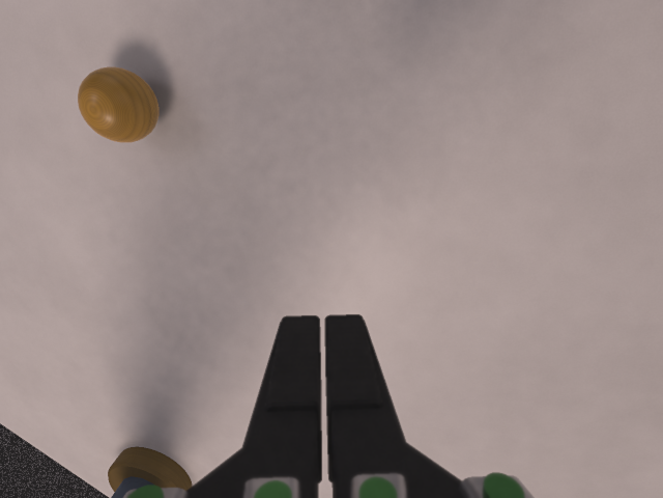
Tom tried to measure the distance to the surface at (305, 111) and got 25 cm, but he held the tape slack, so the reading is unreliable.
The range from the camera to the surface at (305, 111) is 21 cm.
